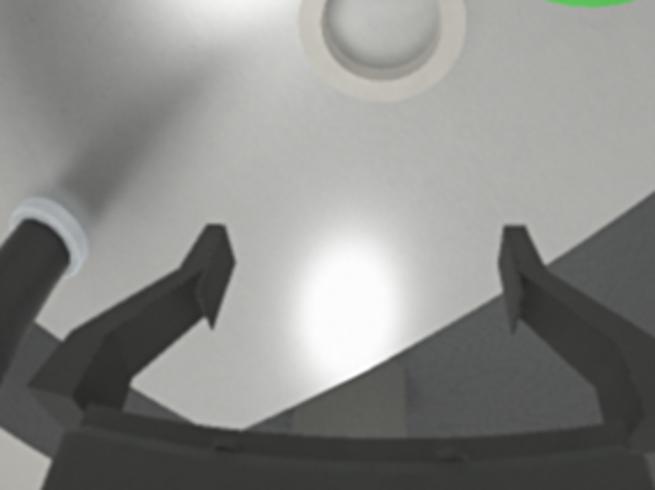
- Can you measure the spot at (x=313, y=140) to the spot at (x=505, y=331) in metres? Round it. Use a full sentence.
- Taking depth into account, the spot at (x=313, y=140) and the spot at (x=505, y=331) are 1.68 m apart.
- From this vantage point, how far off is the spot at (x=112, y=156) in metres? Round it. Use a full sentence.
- The z-distance from the camera to the spot at (x=112, y=156) is 0.39 m.
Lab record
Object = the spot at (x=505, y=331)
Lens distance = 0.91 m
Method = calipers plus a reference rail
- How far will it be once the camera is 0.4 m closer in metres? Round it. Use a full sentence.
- Going by the figure you gave, it's 0.51 m.
